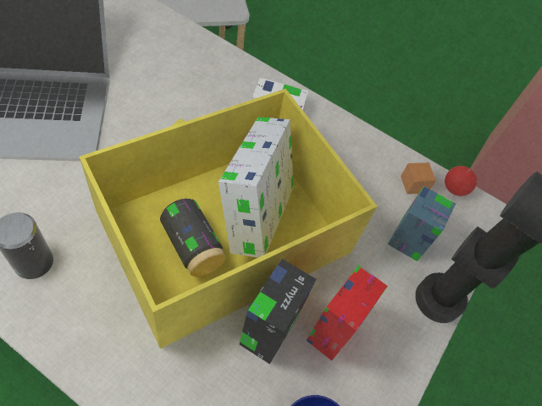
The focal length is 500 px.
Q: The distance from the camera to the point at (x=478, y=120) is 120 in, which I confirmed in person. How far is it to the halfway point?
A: 60 in
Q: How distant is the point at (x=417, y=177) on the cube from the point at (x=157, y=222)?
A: 27 in
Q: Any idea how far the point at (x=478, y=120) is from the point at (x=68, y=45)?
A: 97.9 in
